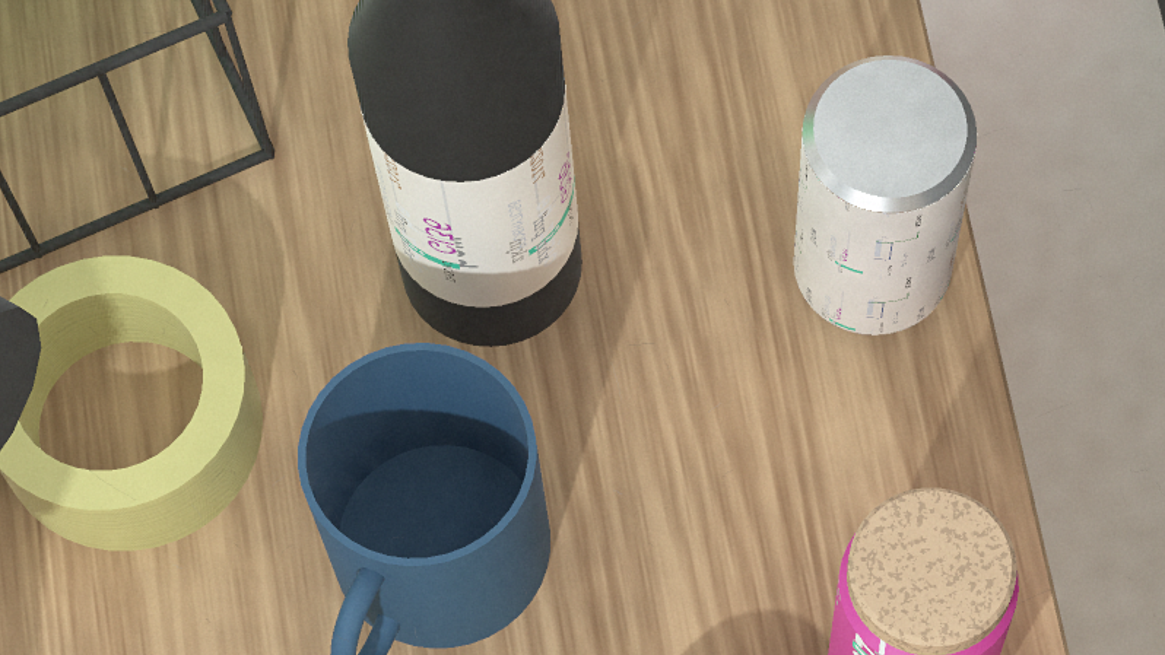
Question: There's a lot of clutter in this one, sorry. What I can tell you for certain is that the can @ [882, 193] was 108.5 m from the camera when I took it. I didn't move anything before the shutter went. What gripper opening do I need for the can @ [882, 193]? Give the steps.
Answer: 108.5 m can't be right, so I'll go by the picture.
Depth: about 108.5 cm
Edge pixels: (799, 189), (965, 201)
Span in the image = sqrt((965 - 799)^2 + (201 - 189)^2) = 166 px
Focal length: about 2850 px
Actual span = depth * span in the image / focal length = 108.5 * 166 / 2850 = 6.3 cm
